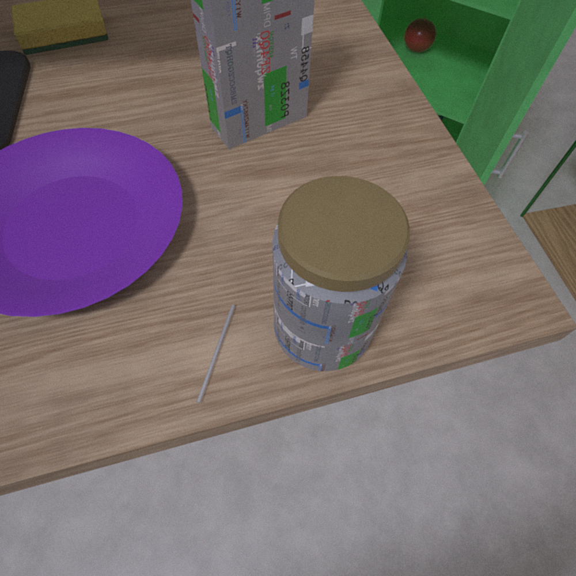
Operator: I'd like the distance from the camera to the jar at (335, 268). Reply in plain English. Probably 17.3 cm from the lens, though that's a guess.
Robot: It's roughly 22.1 cm from the lens.
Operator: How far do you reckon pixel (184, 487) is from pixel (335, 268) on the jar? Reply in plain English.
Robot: They're about 82.7 cm apart.
